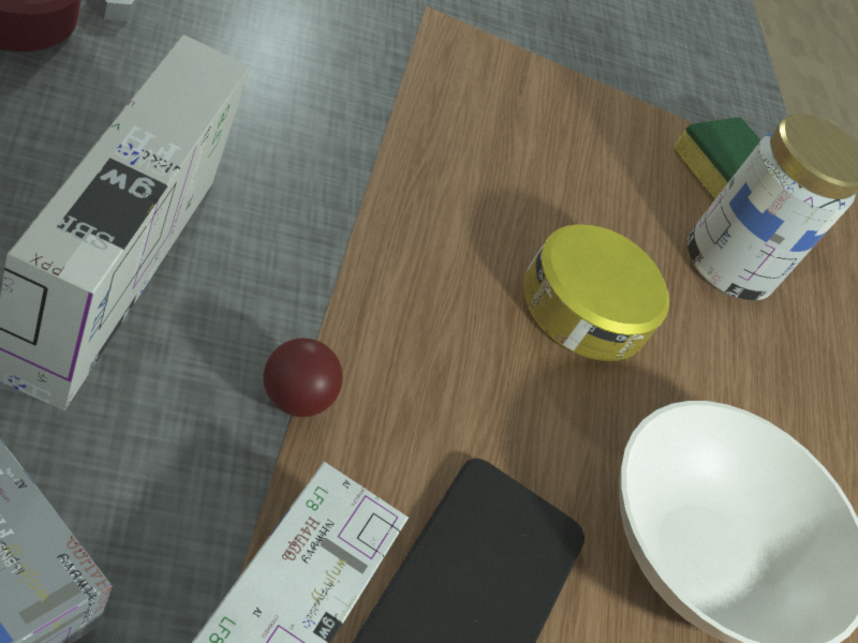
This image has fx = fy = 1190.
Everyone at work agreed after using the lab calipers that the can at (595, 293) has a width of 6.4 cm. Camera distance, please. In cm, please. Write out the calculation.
Actual size = 6.4 cm, as given
Edge pixels: (538, 254), (654, 331)
Size in the image = √((654 - 538)² + (331 - 254)²) = 139 px
Distance from the camera = focal length · actual size / size in the image = 1190 · 6.4 / 139 = 54.8 cm
